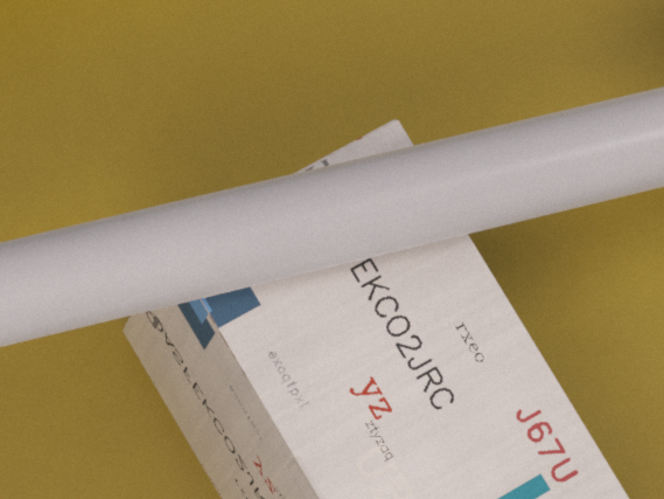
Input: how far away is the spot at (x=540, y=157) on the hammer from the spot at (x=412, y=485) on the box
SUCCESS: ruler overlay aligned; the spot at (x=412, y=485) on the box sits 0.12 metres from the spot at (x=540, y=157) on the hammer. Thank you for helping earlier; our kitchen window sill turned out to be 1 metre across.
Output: I'll go with the given 0.12 metres.
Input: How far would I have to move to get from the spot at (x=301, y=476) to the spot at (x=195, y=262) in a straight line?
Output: 0.08 metres
